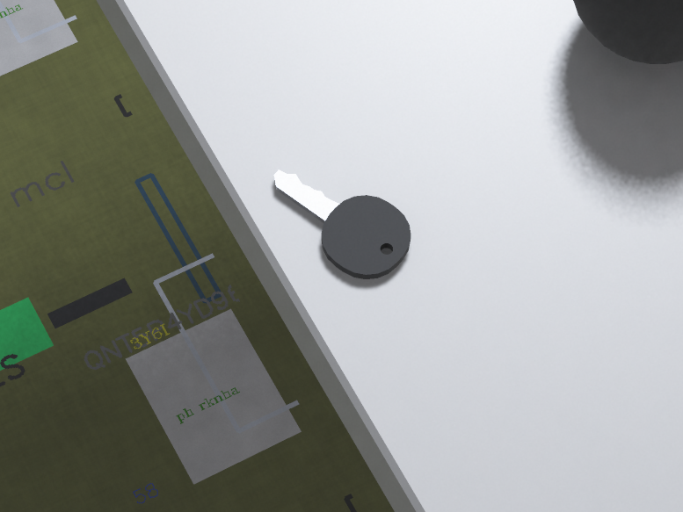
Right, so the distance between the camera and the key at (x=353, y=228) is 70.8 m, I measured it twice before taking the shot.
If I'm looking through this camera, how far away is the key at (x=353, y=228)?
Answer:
About 70.8 cm, going by the photo. Is 70.8 m a typo?
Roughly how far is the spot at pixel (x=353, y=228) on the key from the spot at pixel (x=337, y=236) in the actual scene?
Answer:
Approximately 0.6 cm.
